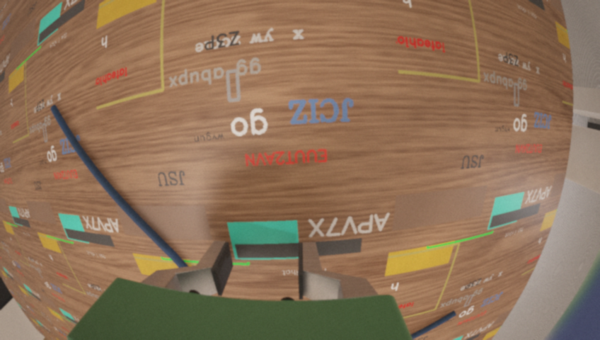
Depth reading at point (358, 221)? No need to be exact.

The camera sees point (358, 221) at a depth of 13 centimeters.

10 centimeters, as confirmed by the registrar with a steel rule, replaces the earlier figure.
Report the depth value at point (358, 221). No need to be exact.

Point (358, 221) sits 10 centimeters from the camera.

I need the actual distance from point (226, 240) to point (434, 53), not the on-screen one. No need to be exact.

In the real scene, point (226, 240) and point (434, 53) are separated by 13 centimeters, point to point.

